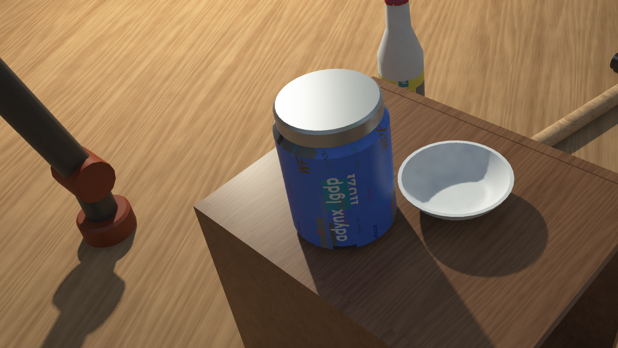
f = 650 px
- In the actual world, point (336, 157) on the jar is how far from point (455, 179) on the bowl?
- 5.6 inches
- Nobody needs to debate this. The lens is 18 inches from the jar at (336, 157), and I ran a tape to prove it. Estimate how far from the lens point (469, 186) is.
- 21.9 inches
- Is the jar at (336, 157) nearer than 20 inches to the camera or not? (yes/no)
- yes
